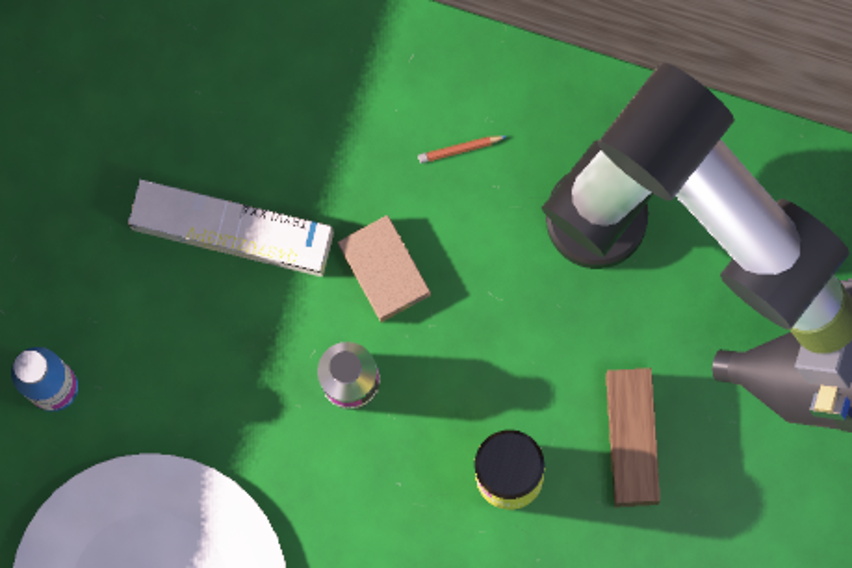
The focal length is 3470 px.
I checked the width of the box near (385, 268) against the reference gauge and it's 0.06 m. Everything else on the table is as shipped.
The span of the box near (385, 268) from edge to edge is 0.06 m.
